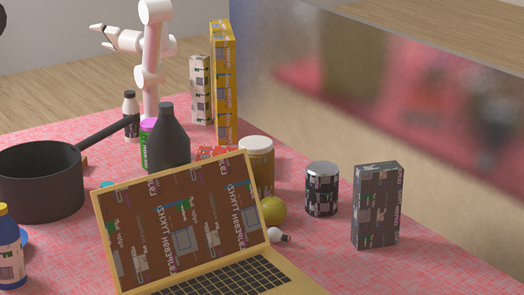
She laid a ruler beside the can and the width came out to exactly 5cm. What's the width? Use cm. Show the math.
Actual size ~ 5.0 cm (your figure)
There's nothing to calculate: the width is 5.0 cm.
